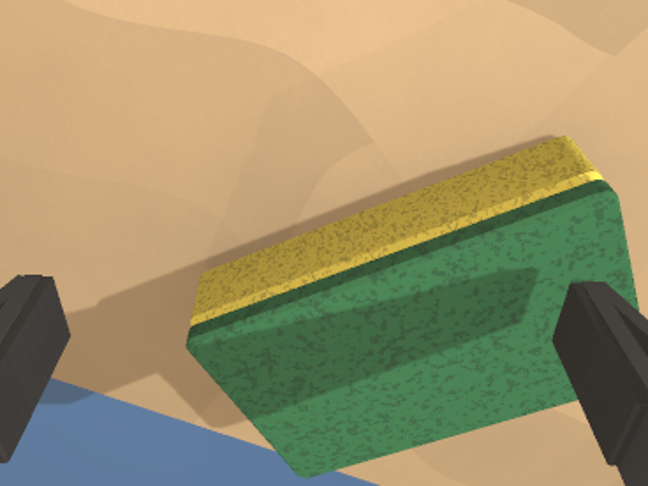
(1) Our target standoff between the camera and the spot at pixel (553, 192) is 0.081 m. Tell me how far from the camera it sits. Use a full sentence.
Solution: The scene depth at the spot at pixel (553, 192) is 0.118 m.
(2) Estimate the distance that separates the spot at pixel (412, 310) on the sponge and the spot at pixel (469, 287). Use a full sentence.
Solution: The distance from the spot at pixel (412, 310) on the sponge to the spot at pixel (469, 287) is 0.013 m.
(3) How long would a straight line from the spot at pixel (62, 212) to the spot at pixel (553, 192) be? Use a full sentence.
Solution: A string stretched from the spot at pixel (62, 212) to the spot at pixel (553, 192) would measure 0.111 m.
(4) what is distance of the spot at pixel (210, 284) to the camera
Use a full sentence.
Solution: The spot at pixel (210, 284) has a depth from the camera of 0.144 m.
